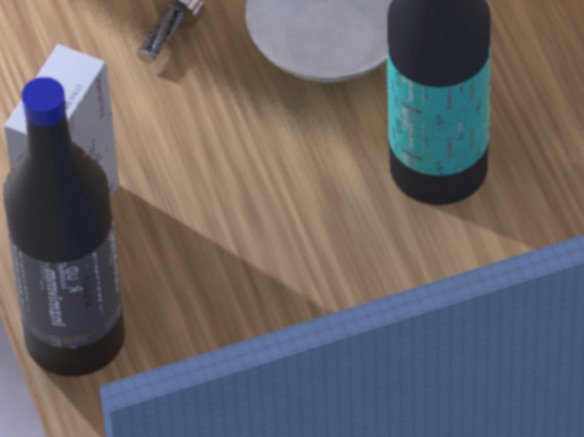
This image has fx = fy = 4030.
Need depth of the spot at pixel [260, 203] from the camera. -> Roughly 3.09 m from the viewpoint.
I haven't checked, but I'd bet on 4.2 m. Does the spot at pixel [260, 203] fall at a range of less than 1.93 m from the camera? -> no
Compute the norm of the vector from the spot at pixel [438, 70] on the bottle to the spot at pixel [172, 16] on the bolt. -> Looks like 0.3 m.
